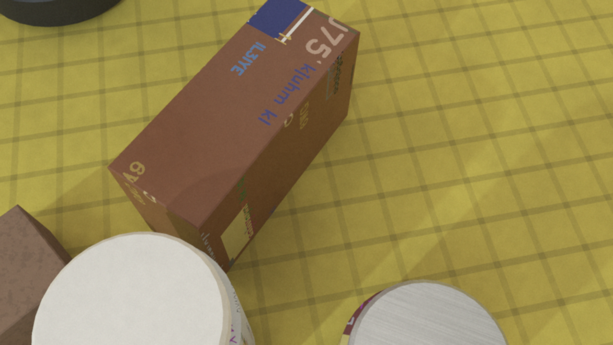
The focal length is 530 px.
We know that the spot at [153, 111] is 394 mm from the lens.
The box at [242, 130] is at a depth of 281 mm.
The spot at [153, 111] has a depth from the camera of 394 mm.
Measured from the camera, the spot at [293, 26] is 313 mm away.
